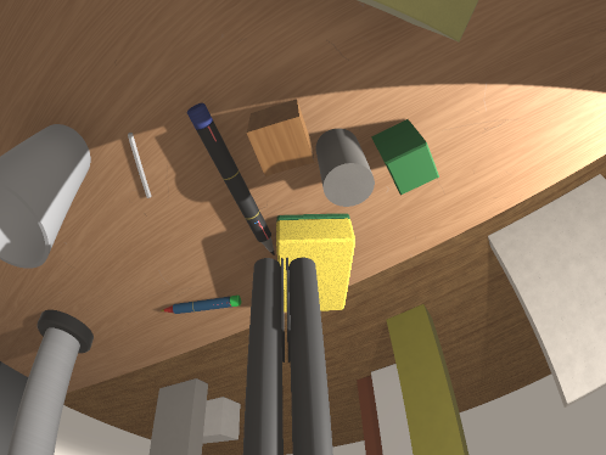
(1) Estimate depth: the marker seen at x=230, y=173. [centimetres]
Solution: 23.5cm, roughly.
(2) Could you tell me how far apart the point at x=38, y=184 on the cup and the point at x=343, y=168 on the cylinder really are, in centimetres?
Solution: I'd say 18.6cm.
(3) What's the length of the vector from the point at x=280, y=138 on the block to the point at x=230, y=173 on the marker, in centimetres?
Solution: The distance is about 5.5cm.
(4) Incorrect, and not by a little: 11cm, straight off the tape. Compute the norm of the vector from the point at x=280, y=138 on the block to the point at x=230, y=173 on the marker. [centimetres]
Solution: 11cm
